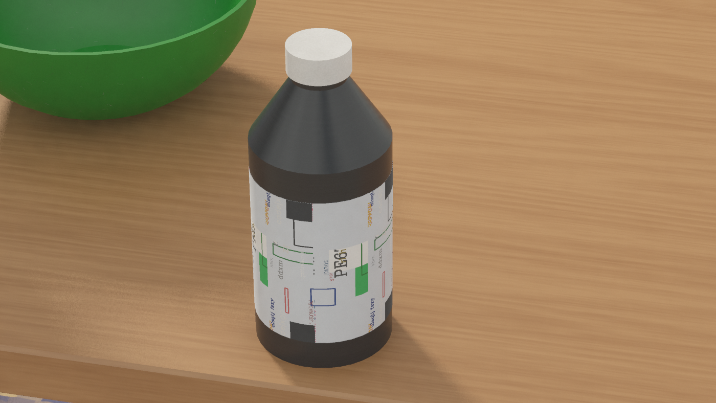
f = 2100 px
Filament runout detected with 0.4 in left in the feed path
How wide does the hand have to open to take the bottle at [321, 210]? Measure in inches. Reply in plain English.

I'd estimate 2.6 in.

